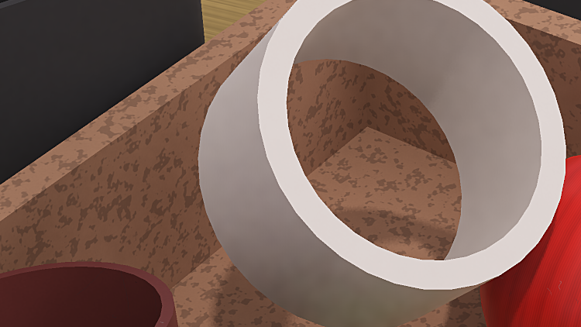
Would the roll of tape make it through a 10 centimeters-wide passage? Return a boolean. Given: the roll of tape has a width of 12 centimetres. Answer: False
